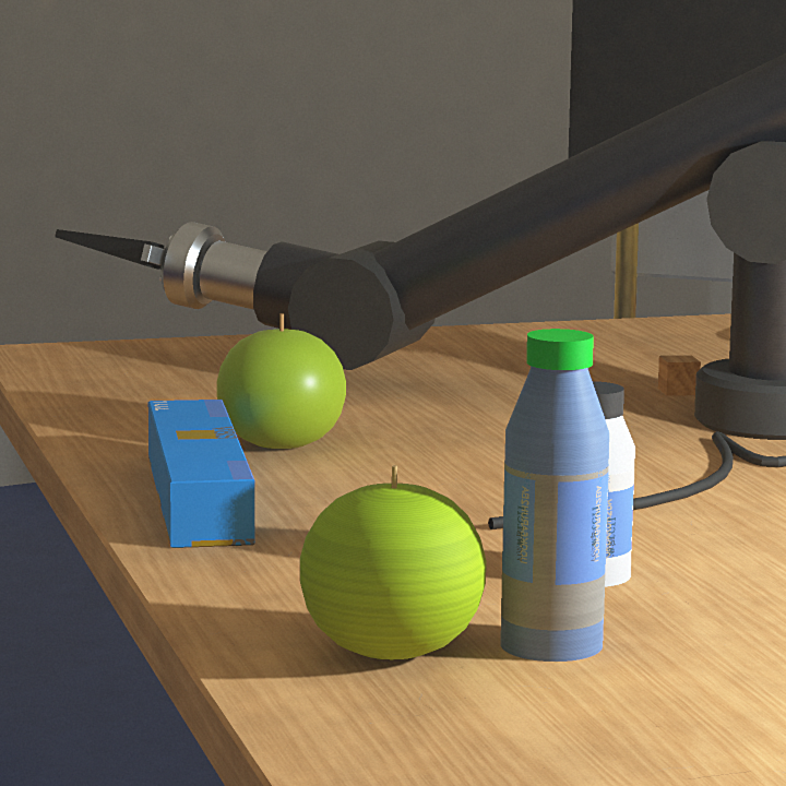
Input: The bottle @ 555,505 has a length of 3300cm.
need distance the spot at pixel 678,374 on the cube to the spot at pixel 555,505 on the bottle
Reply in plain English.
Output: About 57.4cm.
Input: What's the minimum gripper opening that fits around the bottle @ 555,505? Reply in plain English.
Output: My estimate is 4.7cm.
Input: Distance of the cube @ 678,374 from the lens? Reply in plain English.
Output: The depth is 165cm.
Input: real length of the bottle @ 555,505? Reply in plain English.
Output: About 15.1cm, going by the photo. Is 3300cm a typo?
